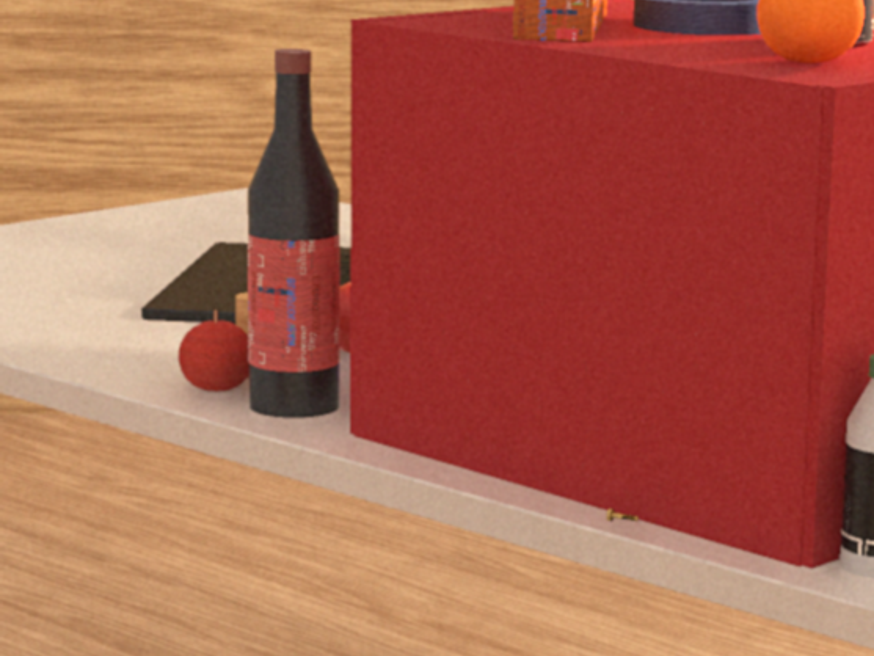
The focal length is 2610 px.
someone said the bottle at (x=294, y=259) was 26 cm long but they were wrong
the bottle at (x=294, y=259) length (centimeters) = 30
